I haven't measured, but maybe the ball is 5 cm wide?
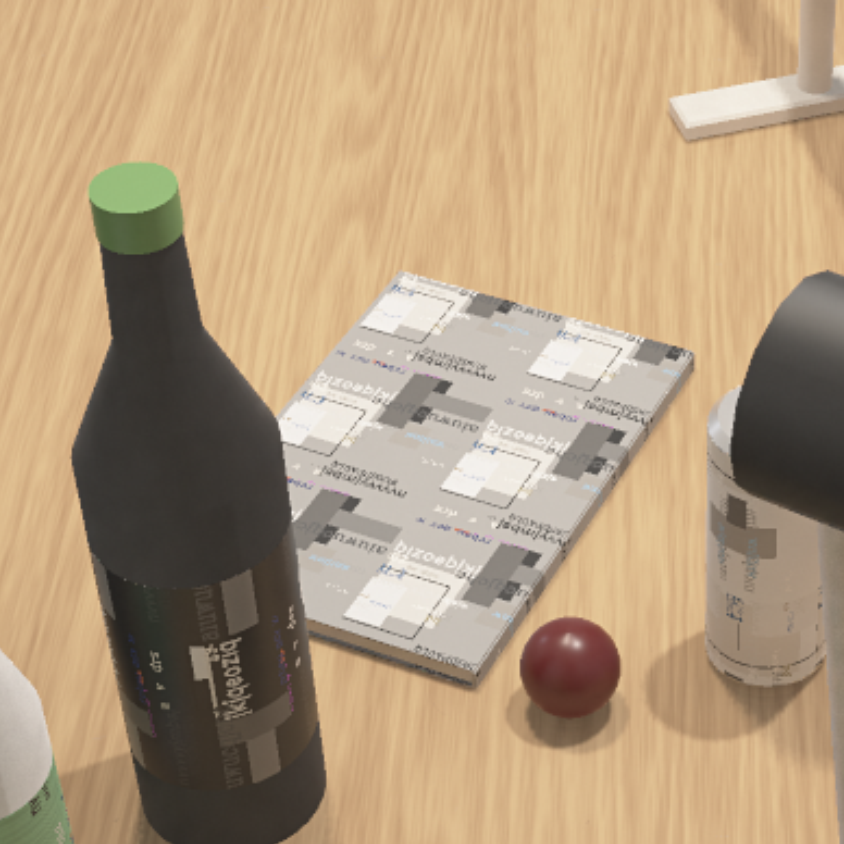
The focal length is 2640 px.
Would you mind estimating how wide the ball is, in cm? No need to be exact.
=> 4 cm or so.
